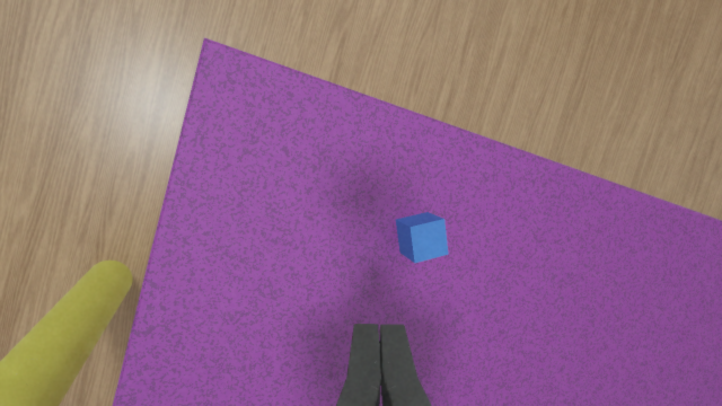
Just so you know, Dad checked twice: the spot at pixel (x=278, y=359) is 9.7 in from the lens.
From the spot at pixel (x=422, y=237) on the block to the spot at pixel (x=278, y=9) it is 24.6 in.
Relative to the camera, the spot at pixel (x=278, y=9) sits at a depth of 28.4 in.
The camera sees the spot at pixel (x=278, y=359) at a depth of 9.7 in.
